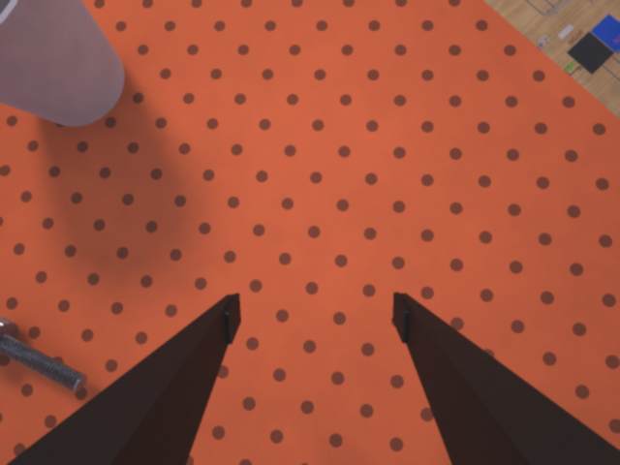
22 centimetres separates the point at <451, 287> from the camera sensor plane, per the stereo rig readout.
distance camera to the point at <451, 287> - 22 centimetres
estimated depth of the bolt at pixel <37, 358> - 21 centimetres
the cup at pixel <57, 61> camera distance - 19 centimetres
